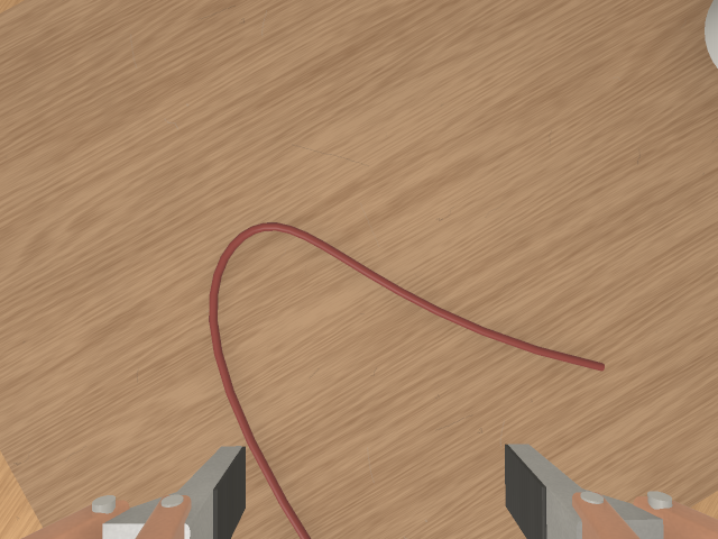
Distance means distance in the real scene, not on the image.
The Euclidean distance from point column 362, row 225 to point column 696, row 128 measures 19.9 cm.
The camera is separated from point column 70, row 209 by 24.2 cm.
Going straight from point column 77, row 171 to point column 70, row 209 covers 2.2 cm.
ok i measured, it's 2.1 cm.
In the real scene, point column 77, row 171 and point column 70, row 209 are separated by 2.1 cm, point to point.
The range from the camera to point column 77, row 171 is 23.5 cm.
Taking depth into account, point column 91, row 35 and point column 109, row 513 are 24.9 cm apart.
